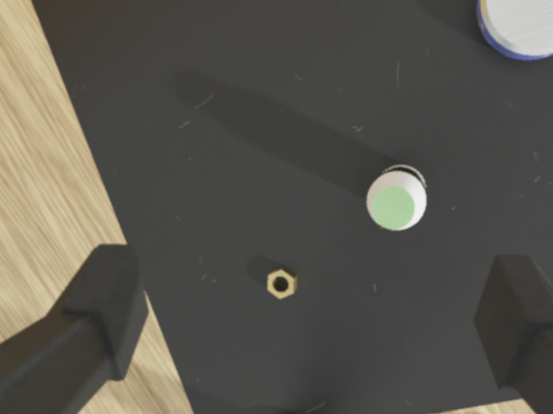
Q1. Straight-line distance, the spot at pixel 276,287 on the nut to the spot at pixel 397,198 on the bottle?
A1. 7.3in

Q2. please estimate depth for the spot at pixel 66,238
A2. 21.4in

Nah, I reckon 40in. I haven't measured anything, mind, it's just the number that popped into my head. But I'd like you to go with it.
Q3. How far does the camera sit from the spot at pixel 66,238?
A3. 21.4in

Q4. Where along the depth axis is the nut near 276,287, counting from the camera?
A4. 18.6in

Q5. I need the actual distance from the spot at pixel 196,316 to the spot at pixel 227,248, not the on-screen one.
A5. 3.4in

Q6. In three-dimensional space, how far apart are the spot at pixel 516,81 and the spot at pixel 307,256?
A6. 9.4in

